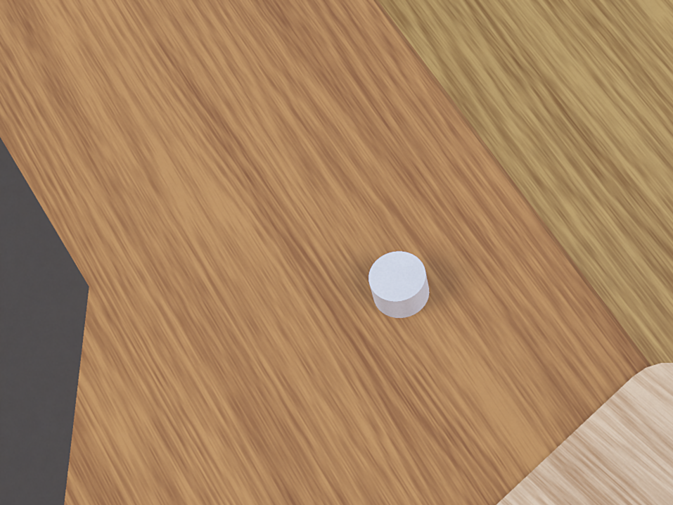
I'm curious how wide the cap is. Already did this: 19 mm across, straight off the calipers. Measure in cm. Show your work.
True span ≈ 1.9 cm (from the question)
So the width is 1.9 cm.
